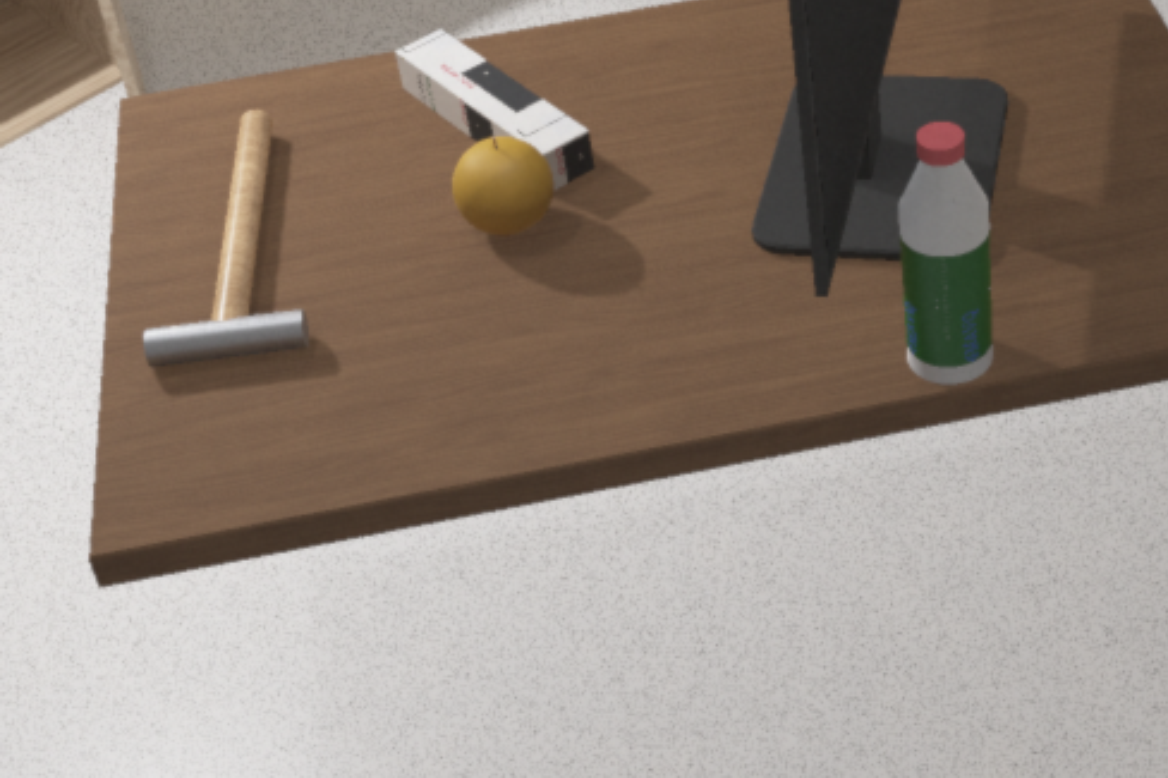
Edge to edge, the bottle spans 0.2 feet.
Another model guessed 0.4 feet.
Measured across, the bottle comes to 0.2 feet.
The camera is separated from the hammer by 5.4 feet.
